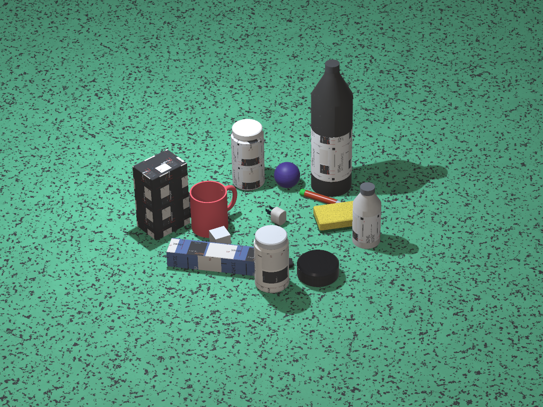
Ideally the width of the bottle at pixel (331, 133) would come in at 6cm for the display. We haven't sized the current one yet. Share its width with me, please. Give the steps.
Depth ≈ 349.6 cm
Edge pixels: (311, 128), (352, 128)
Span in the image = 352 - 311 = 41 px
Focal length ≈ 1660 px
True span = depth × span in the image / focal length = 349.6 × 41 / 1660 = 8.6 cm
